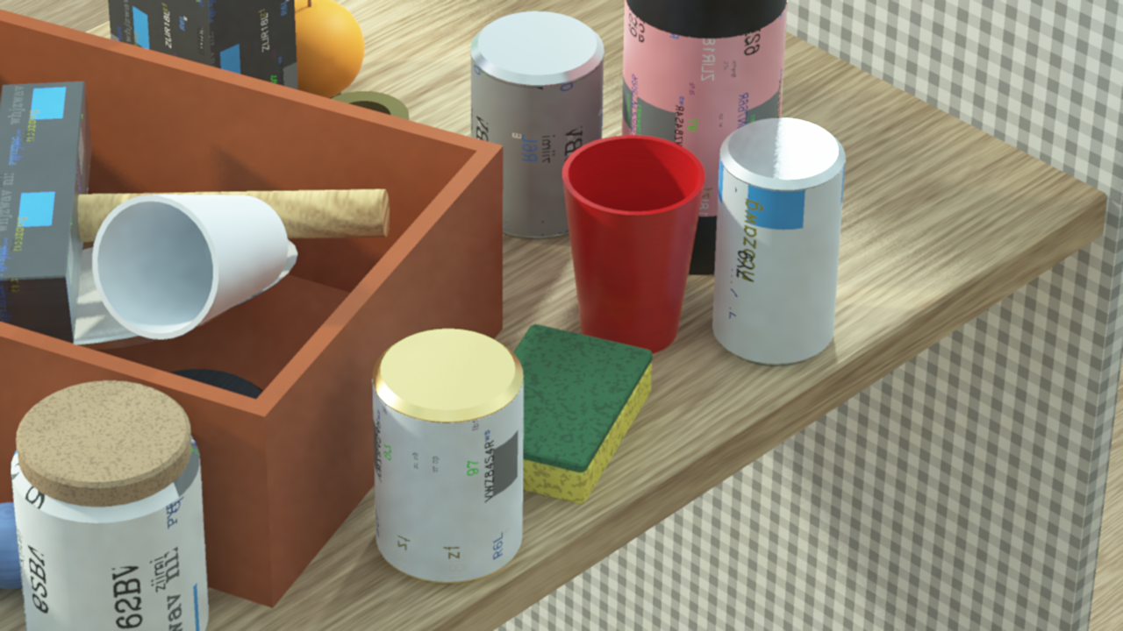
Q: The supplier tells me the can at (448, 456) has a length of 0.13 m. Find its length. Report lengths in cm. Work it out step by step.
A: Physical span ≈ 13.0 cm (from the question)
So the length is 13.0 cm.
